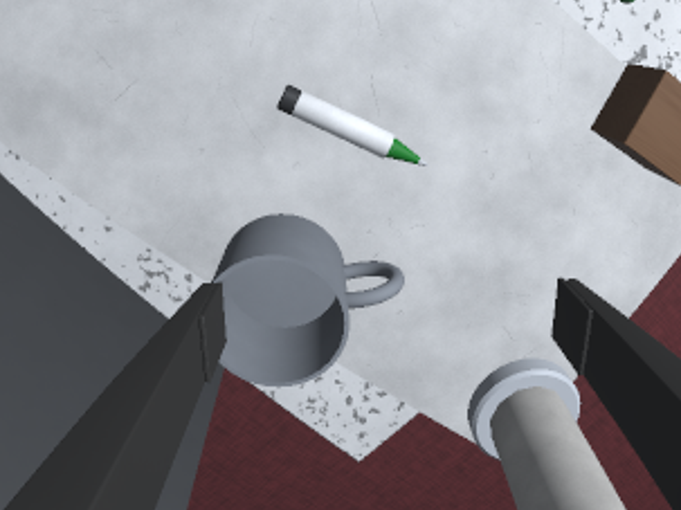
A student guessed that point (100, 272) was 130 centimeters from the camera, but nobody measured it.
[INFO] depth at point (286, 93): 36.8 centimeters
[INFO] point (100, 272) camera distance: 99.2 centimeters
